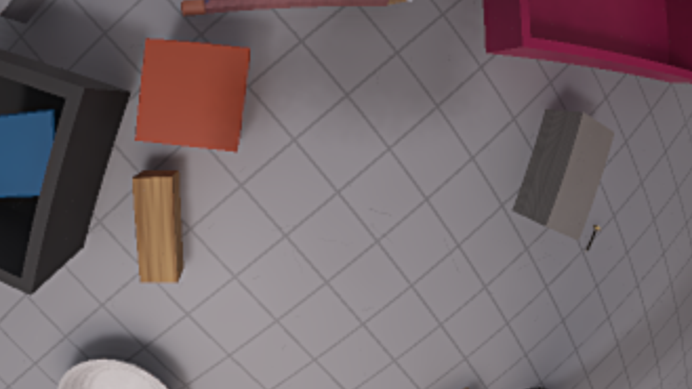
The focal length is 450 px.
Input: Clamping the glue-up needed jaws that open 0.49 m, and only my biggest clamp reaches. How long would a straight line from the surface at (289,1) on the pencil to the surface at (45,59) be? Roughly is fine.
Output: 0.16 m
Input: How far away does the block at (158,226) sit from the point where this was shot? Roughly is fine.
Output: 0.24 m
